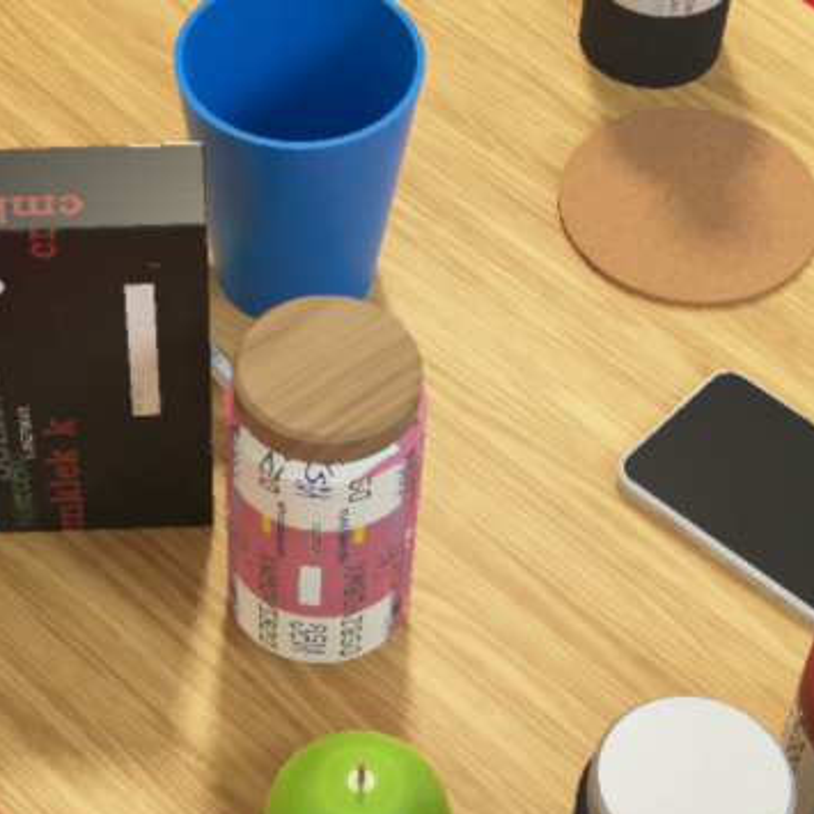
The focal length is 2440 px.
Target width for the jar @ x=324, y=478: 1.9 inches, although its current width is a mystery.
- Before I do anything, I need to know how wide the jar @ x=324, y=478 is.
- 2.5 inches
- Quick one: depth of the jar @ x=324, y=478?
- 29.8 inches
